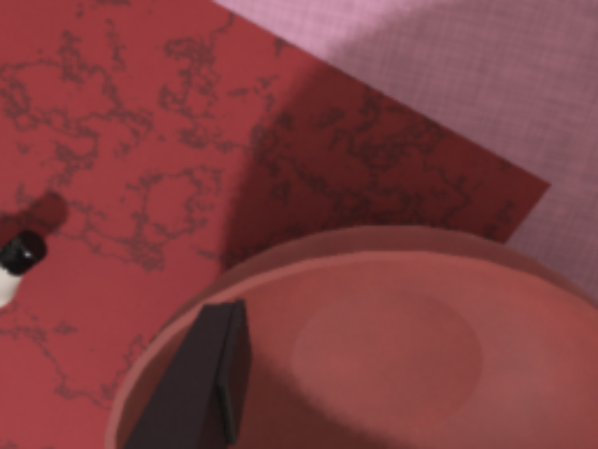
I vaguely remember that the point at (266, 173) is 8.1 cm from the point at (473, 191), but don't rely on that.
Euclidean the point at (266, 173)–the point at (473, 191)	7.1 cm
